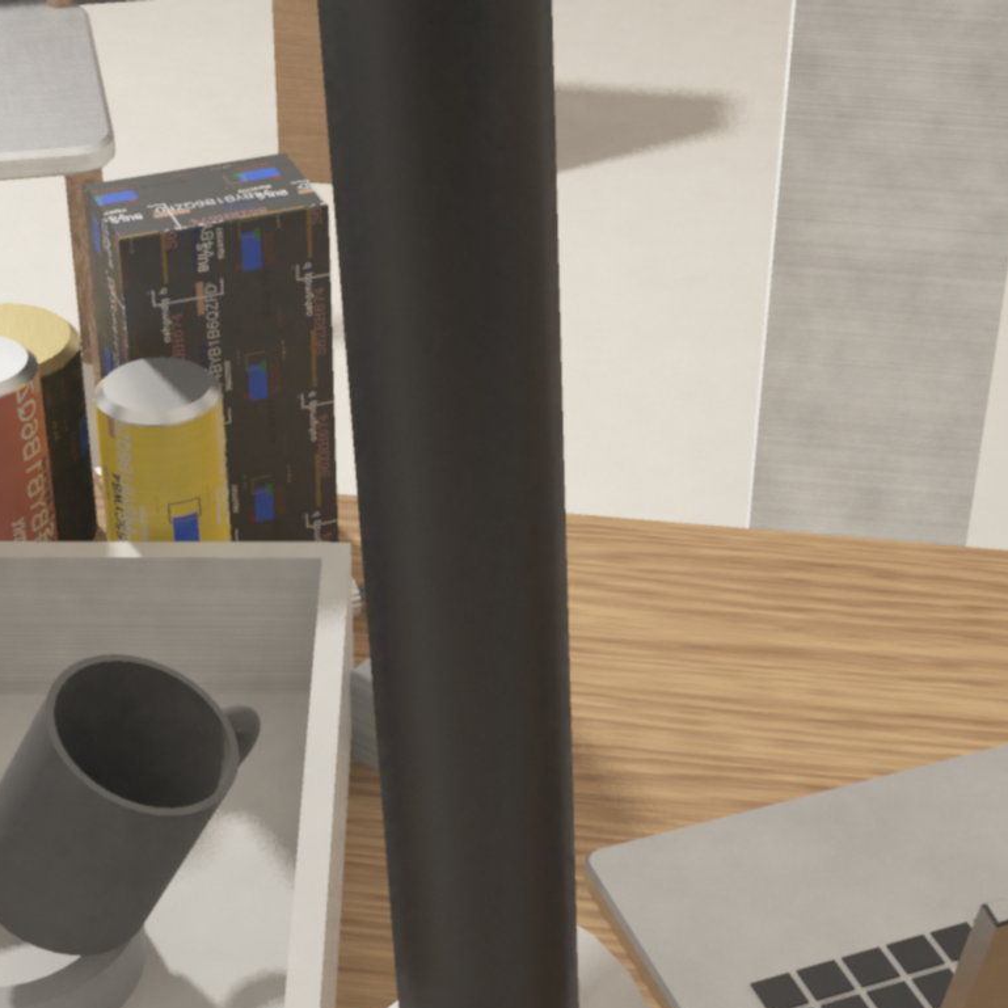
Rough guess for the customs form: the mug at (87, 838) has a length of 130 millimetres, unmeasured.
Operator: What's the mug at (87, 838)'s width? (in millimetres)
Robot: roughly 69 mm
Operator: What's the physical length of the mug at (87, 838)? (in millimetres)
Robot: roughly 108 mm
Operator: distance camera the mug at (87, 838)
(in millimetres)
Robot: roughly 781 mm
